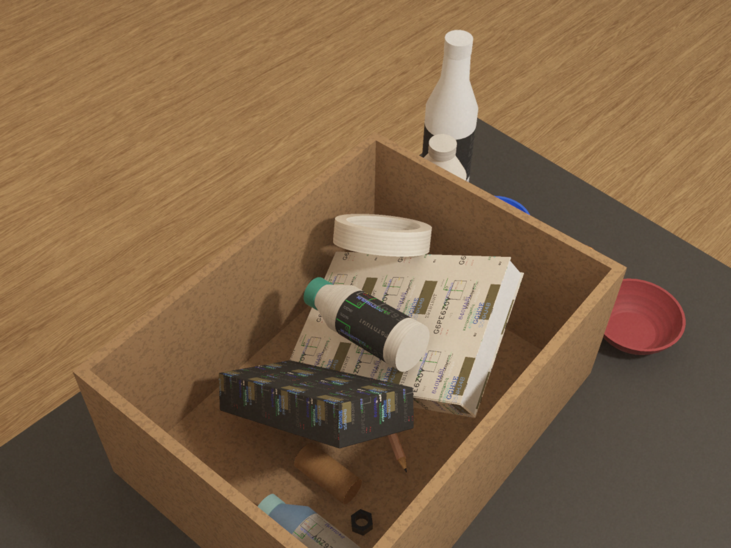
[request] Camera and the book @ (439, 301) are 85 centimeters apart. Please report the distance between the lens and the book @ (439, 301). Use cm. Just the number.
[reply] 85
